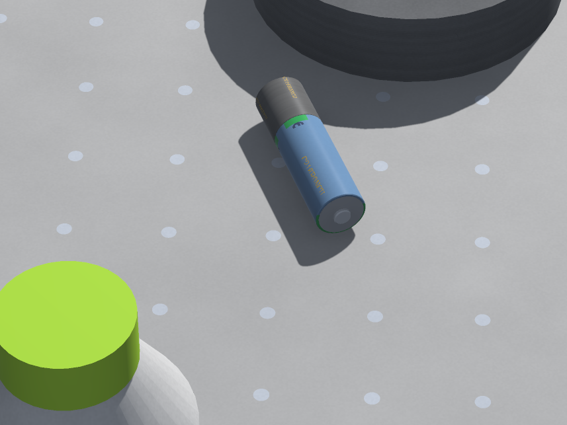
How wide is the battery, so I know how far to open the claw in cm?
1.4 centimeters
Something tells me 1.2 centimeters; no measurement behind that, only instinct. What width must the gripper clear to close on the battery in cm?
1.4 centimeters
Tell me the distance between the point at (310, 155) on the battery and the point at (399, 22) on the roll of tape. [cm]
5.2 centimeters
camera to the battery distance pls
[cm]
73.1 centimeters
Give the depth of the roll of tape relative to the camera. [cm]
75.8 centimeters
